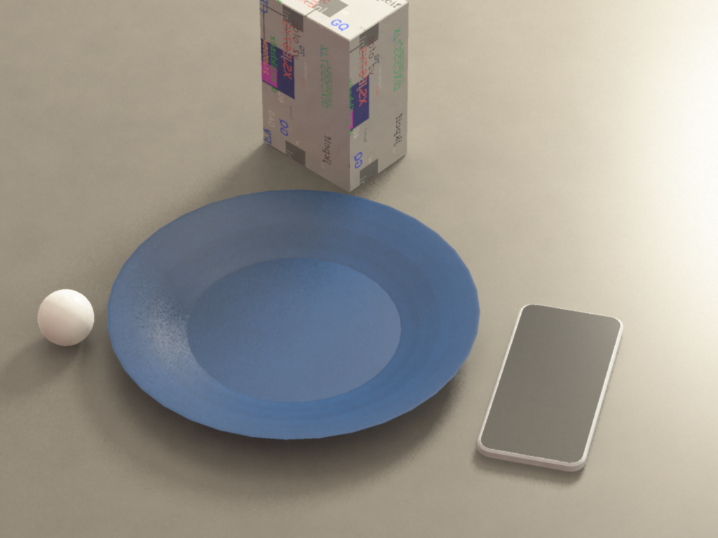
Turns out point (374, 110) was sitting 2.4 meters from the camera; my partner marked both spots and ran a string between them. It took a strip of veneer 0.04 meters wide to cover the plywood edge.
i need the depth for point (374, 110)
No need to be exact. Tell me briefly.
Relative to the camera, point (374, 110) sits at a depth of 2.4 meters.
